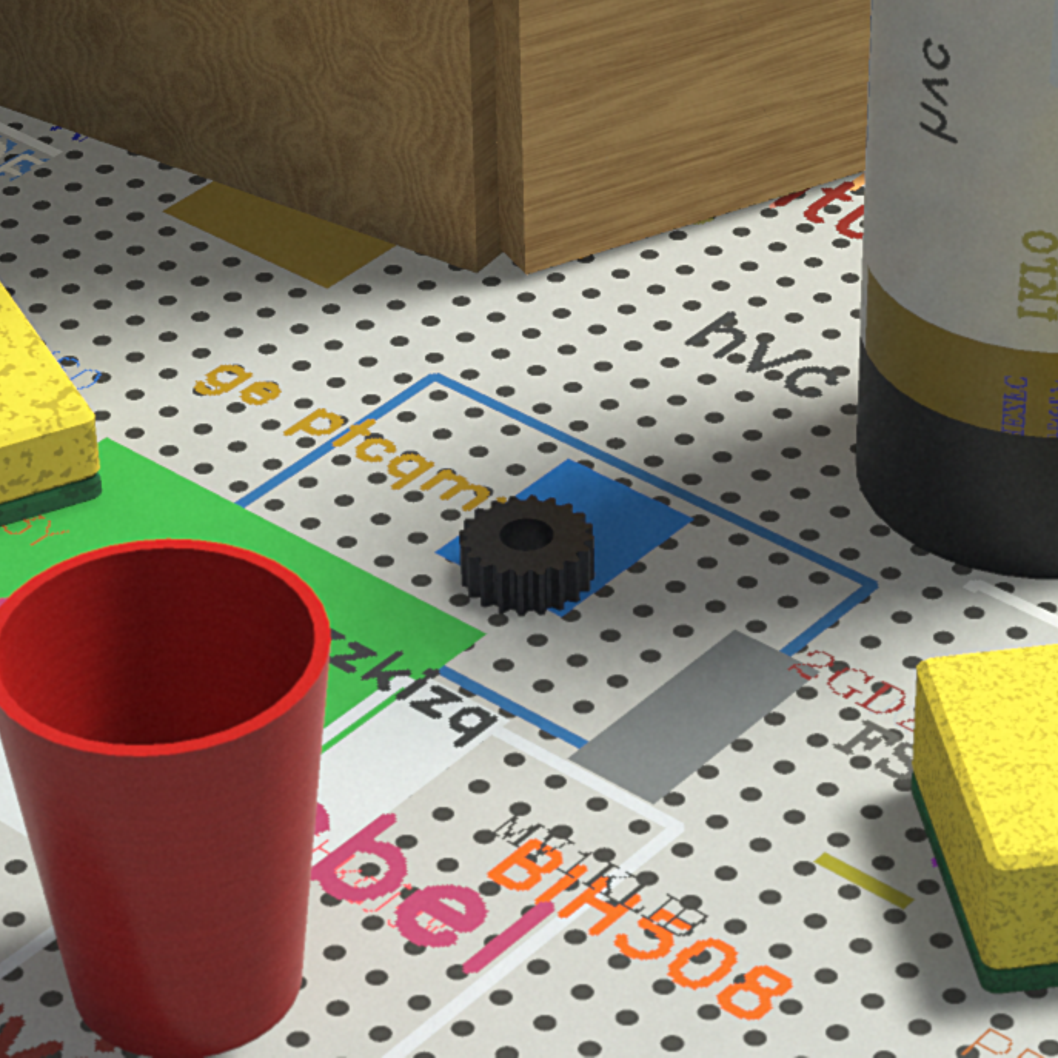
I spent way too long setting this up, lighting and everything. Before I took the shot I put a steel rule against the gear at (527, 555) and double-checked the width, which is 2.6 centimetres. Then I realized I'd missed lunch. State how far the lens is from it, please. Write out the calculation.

True size: about 2.6 cm (from the question)
Edges: (461, 555), (593, 555)
Size in pixels = 593 - 461 = 132 px
Focal length: about 4030 px
Distance = focal length * true size / size in pixels = 4030 * 2.6 / 132 = 79.4 cm
